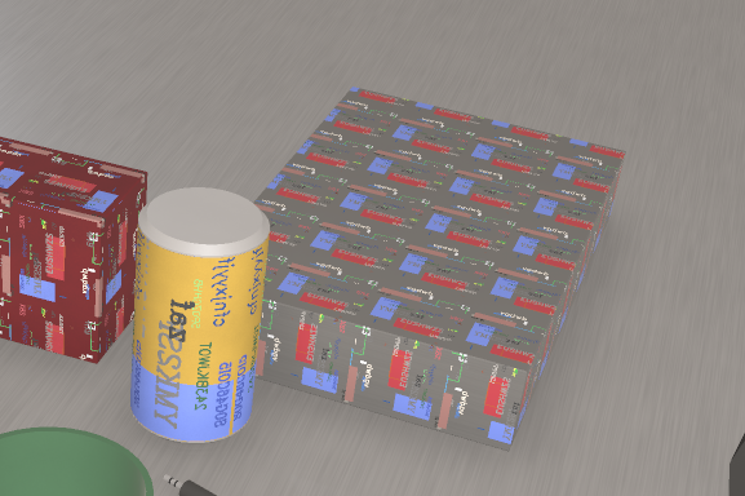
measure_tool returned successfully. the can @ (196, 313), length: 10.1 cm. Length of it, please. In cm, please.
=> 10.1 cm
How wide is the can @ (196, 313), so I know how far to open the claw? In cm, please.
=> 4.8 cm
